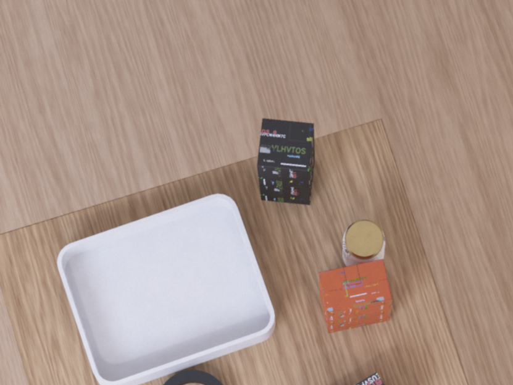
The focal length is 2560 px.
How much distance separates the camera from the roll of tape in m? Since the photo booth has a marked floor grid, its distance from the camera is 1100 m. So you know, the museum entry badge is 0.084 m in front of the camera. That 1100 m doesn't fit this picture. I'd estimate 3.7 m.
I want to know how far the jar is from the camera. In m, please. Roughly 3.64 m.
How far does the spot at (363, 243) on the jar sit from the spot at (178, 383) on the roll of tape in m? Roughly 0.34 m.
